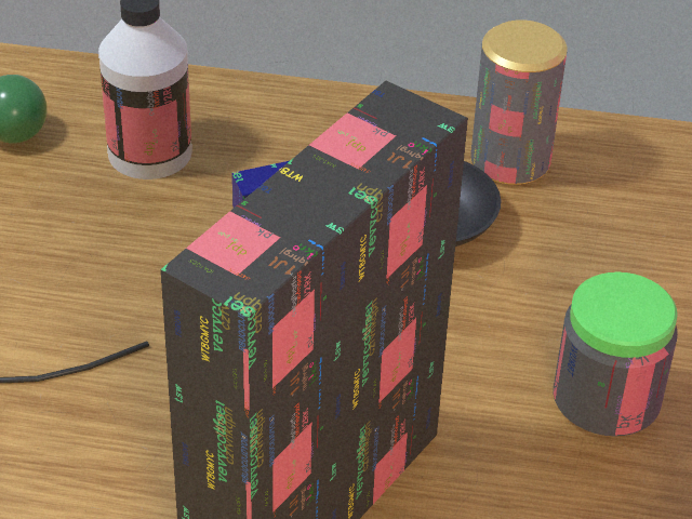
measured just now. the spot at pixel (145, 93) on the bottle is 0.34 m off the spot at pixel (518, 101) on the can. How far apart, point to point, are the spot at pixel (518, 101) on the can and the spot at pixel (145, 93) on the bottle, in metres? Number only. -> 0.34
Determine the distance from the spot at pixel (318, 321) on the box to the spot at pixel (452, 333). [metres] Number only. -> 0.389
